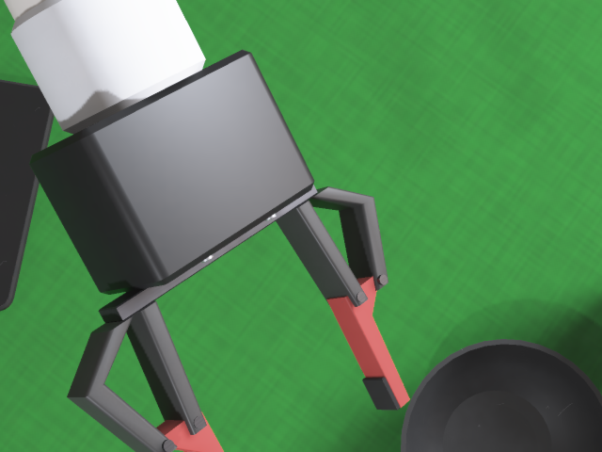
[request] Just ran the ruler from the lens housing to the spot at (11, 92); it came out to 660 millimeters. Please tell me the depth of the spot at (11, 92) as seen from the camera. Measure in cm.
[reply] 66 centimetres
